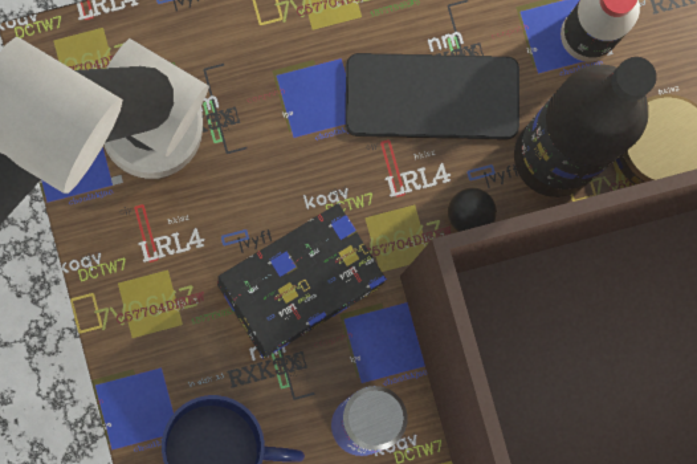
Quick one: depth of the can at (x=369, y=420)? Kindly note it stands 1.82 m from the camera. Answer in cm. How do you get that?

Depth = 182.0 cm, as given
So the depth is 182.0 cm.
